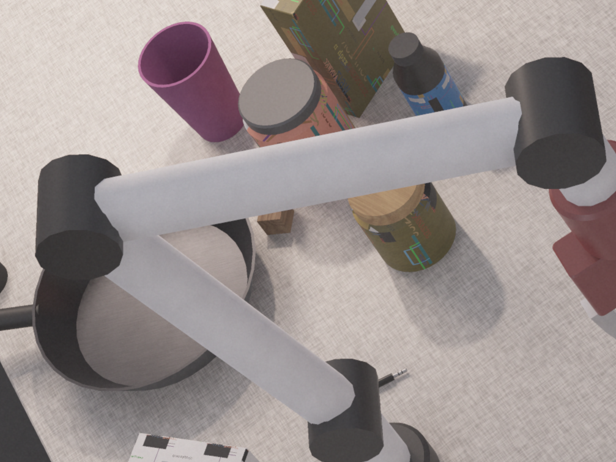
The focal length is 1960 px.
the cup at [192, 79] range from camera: 1.92 m
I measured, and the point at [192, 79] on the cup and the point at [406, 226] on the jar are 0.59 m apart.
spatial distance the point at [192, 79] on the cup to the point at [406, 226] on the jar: 0.59 m
